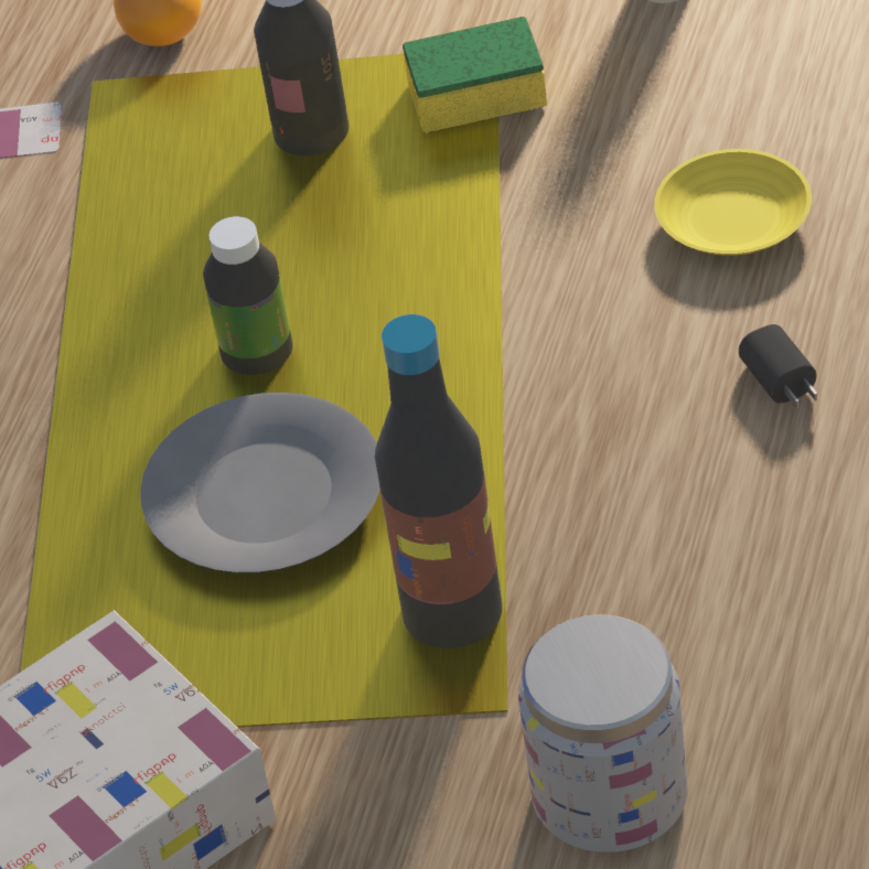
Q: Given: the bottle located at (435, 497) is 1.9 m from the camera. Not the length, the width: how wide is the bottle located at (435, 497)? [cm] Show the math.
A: Distance from the camera ≈ 190.0 cm (as stated)
Edge pixels: (381, 489), (483, 472)
Size in the image = √((483 − 381)² + (489 − 472)²) = 103 px
Focal length ≈ 3180 px
Real size = distance from the camera × size in the image ÷ focal length = 190.0 × 103 ÷ 3180 = 6.2 cm
